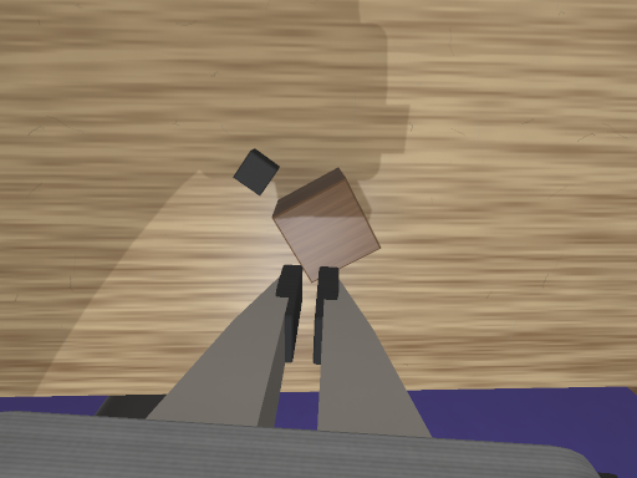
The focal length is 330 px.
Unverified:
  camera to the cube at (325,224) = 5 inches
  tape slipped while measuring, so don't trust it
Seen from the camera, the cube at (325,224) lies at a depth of 7 inches.
